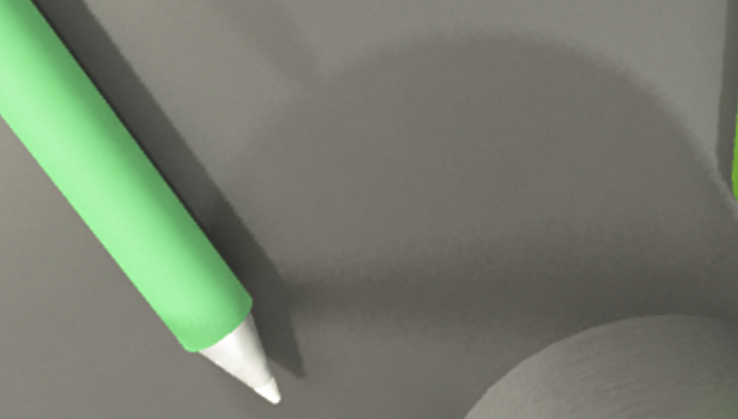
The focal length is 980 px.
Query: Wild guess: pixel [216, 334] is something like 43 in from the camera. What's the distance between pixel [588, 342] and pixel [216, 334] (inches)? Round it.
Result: Straight-line distance, pixel [588, 342] to pixel [216, 334]: 3 in.
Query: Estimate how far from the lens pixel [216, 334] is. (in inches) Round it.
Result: Along the camera's viewing axis, pixel [216, 334] is 7 in out.
